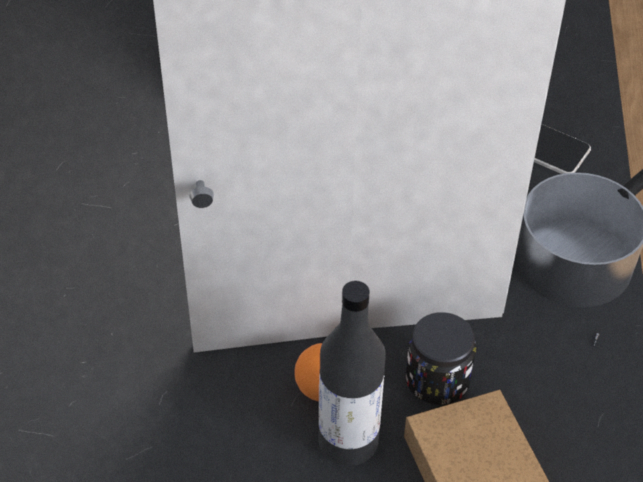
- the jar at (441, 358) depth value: 153 cm
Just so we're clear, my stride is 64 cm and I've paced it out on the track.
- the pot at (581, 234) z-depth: 179 cm
